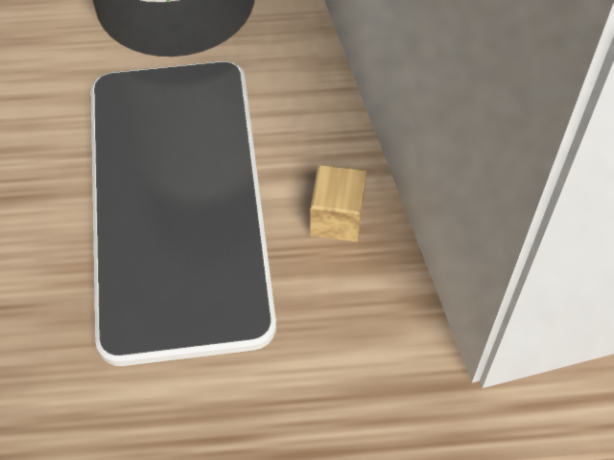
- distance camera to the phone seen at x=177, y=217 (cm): 44
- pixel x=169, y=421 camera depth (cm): 40
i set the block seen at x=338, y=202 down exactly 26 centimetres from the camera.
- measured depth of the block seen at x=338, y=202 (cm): 26
